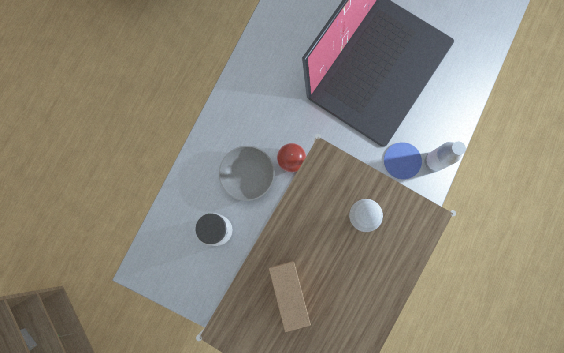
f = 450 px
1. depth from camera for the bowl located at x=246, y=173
110.9 cm
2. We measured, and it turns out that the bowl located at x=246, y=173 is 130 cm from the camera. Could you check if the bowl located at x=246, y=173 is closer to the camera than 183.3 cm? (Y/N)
Y
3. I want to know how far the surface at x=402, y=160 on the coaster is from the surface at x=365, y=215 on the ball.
48.8 cm
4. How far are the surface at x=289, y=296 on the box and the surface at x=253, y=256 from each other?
12.6 cm
